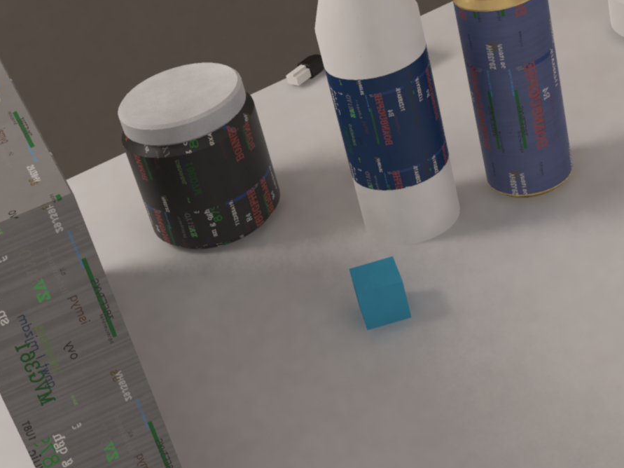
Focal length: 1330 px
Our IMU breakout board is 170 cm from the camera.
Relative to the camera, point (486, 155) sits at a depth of 81.8 cm.
